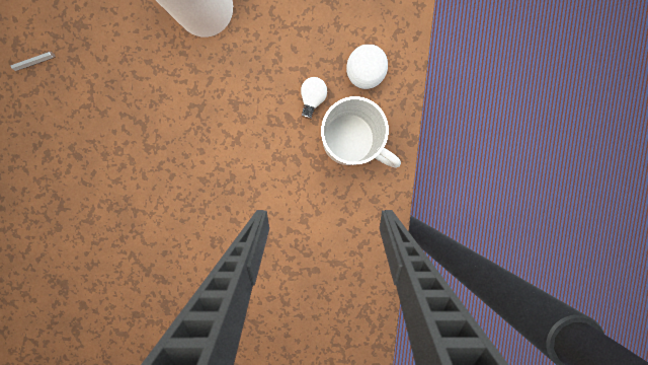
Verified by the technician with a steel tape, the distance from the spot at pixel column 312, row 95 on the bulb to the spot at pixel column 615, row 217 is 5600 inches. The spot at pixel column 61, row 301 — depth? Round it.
I'd estimate 16 inches.

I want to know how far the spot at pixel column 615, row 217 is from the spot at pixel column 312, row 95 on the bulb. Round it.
That 5600 inches doesn't fit this picture. I'd estimate 69 inches.

